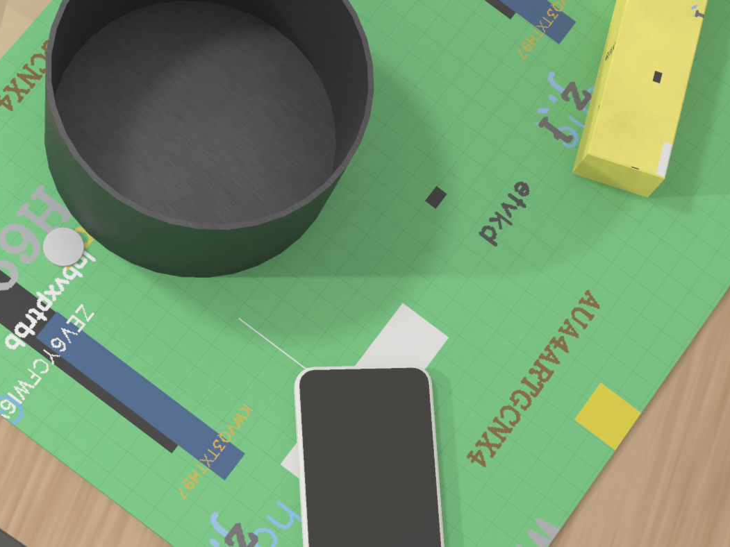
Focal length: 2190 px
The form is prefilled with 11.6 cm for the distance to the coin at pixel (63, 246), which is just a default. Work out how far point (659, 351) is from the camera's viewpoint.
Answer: around 122.8 cm
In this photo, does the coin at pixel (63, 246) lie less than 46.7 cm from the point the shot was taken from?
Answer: no
